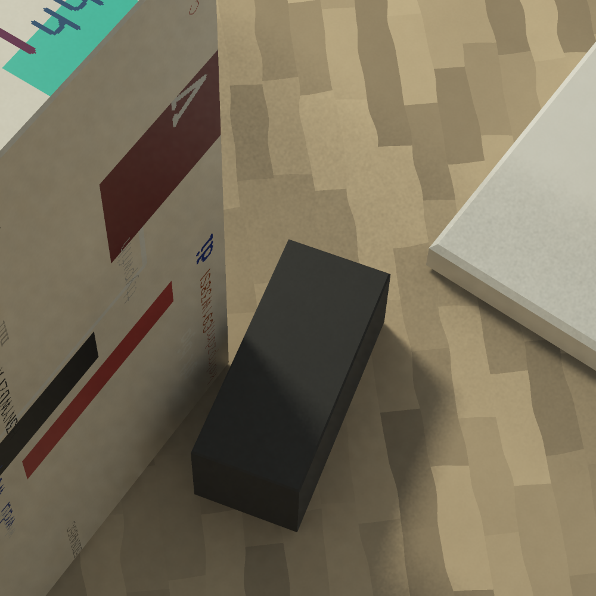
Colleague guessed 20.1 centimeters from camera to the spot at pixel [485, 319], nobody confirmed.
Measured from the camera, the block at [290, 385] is 51.4 centimeters away.
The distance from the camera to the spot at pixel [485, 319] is 56.3 centimeters.
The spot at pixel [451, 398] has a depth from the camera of 54.9 centimeters.
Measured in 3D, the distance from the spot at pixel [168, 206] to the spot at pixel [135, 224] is 1.6 centimeters.
